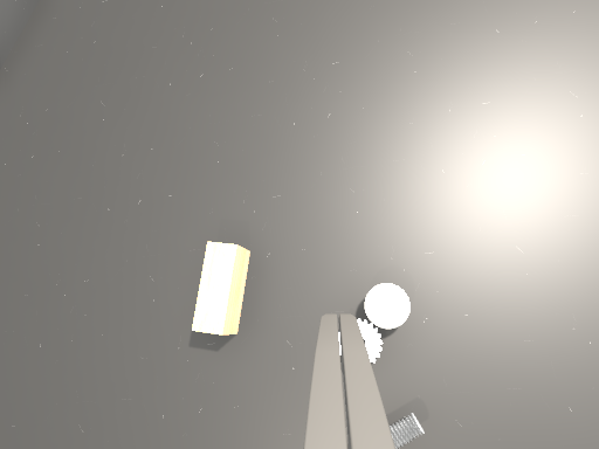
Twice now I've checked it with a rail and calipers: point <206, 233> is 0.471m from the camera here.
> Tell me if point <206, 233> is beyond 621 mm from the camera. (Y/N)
N
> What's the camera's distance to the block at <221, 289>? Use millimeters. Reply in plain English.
The camera is 408 mm from the block at <221, 289>.
